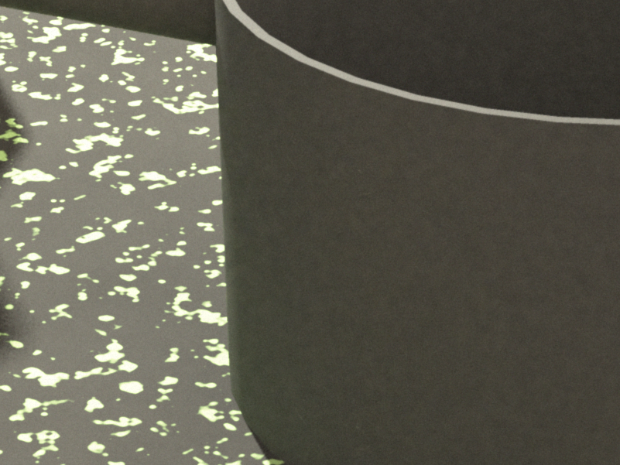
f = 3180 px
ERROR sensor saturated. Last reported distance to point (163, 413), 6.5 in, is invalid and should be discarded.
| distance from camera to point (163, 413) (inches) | 32.6 |
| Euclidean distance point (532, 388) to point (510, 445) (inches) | 0.7 |
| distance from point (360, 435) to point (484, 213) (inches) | 3 |
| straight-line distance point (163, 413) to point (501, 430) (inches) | 4.4 |
